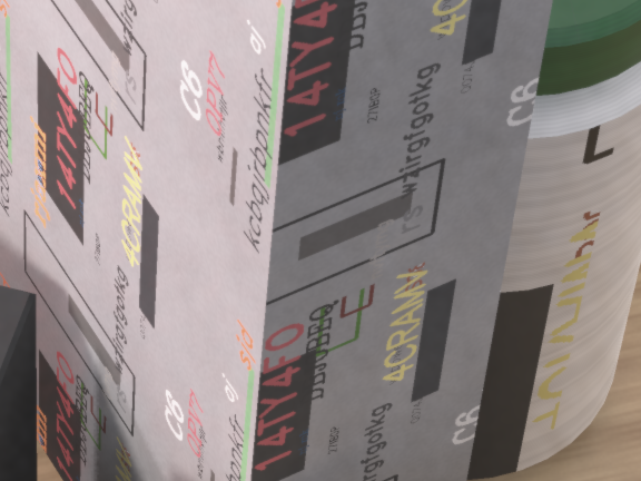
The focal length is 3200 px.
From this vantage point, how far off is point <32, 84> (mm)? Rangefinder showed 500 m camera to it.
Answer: It looks closer to 497 mm, so I'd double-check that 500 m.
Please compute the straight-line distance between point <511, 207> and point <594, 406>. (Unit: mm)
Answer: Approximately 121 mm
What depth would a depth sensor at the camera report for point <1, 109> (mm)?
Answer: Approximately 517 mm
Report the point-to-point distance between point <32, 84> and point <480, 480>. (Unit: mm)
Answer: Approximately 125 mm
